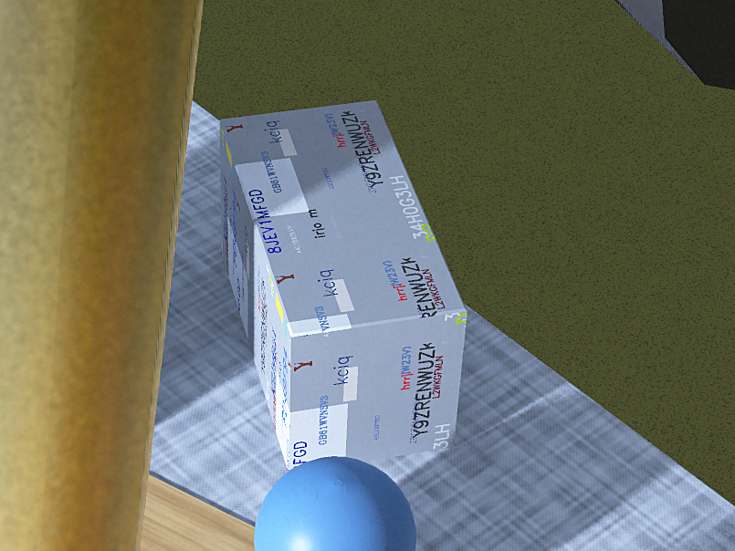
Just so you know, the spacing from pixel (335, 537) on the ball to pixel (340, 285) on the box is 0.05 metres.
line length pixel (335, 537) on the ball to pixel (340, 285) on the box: 0.05 metres
